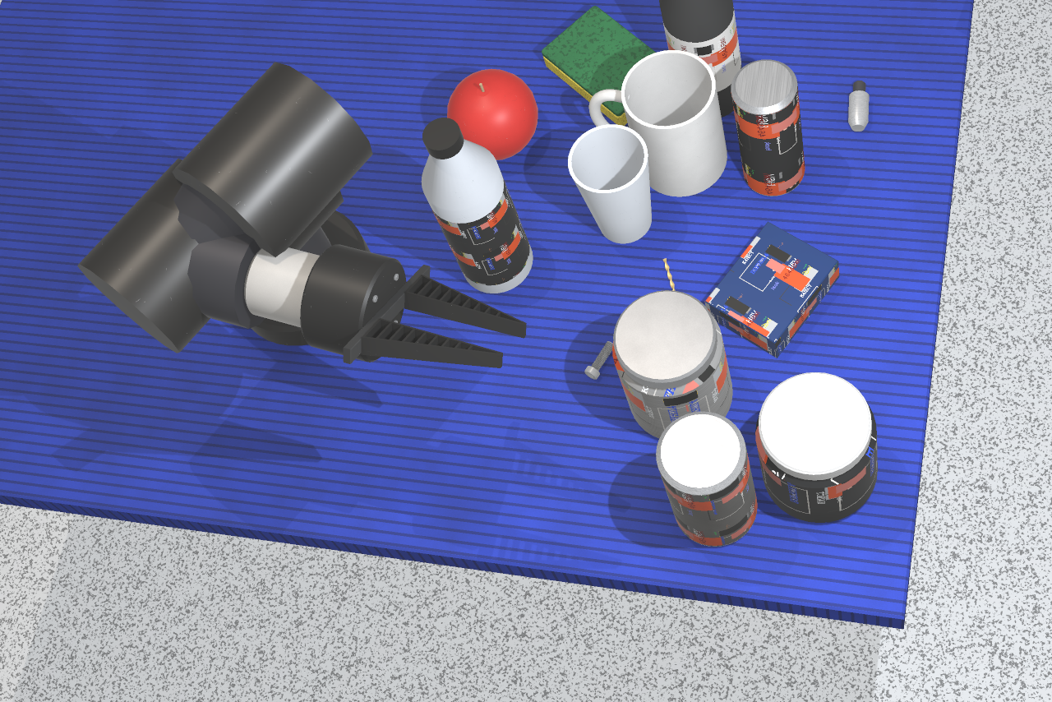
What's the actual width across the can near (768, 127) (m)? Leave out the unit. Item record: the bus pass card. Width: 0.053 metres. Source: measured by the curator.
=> 0.05
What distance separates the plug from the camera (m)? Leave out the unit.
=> 1.42
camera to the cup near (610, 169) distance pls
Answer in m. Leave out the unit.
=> 1.4
